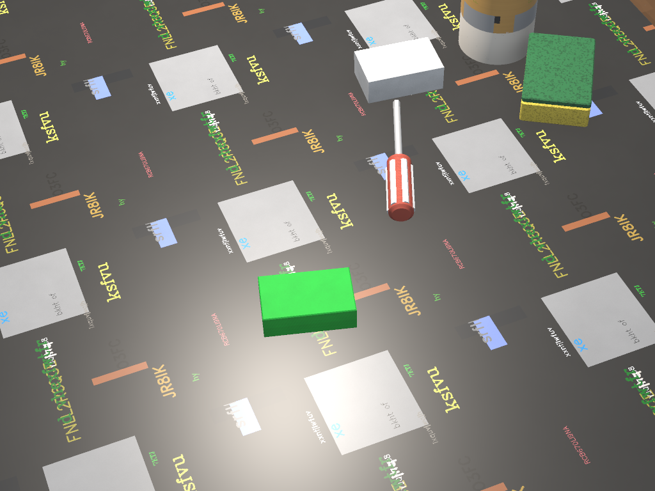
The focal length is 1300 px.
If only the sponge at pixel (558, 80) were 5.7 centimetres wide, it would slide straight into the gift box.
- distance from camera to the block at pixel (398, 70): 126.9 centimetres
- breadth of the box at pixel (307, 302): 5.2 centimetres
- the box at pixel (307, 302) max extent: 7.8 centimetres
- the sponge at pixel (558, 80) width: 6.5 centimetres
